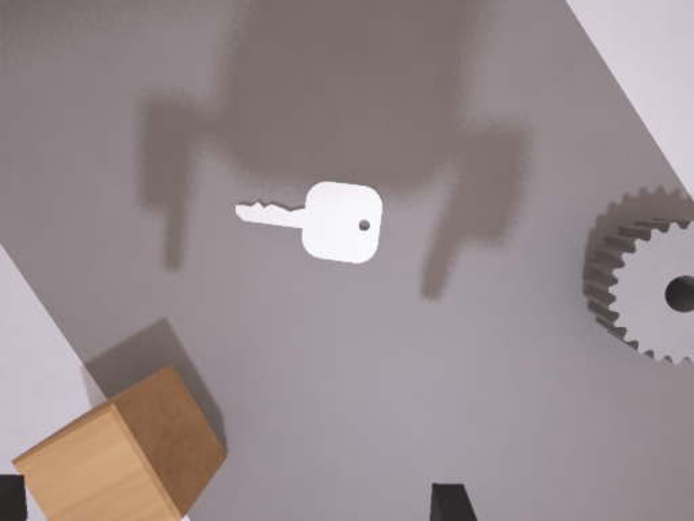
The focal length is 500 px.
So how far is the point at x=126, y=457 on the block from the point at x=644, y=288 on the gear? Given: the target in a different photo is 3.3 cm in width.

15.4 cm

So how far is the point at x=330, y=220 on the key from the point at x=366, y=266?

2 cm

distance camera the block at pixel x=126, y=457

14.5 cm

